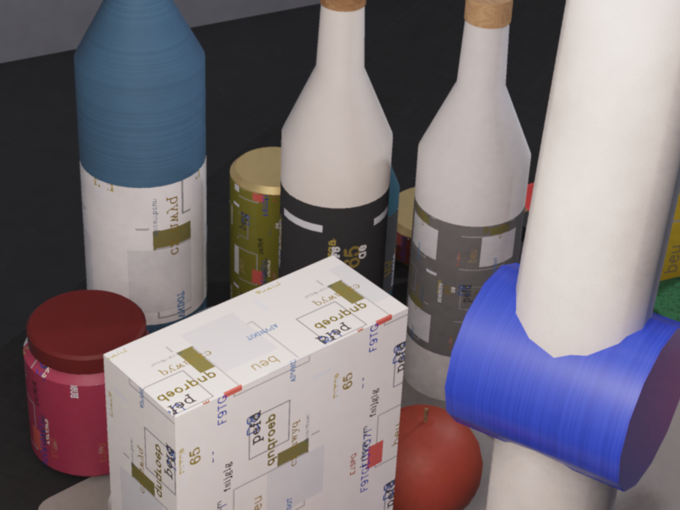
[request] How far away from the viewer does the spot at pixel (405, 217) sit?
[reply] 129.8 centimetres
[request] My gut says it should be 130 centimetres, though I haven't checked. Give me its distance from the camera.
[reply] 129.8 centimetres
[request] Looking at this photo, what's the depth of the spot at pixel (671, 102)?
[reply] 75.6 centimetres
